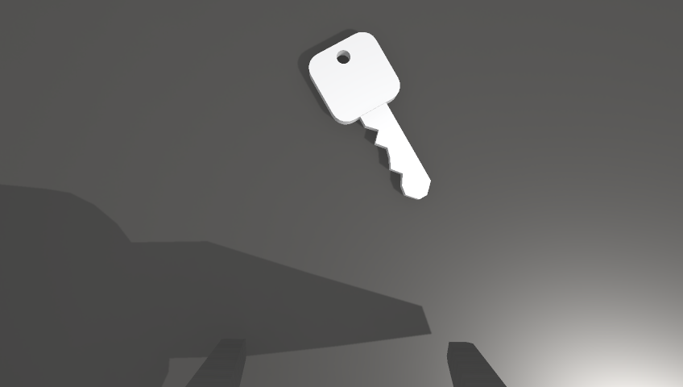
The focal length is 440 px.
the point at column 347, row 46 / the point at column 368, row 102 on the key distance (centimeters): 1.7
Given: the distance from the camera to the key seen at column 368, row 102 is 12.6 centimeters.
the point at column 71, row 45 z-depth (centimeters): 12.6
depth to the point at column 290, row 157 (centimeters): 12.8
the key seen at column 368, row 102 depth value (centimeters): 12.6
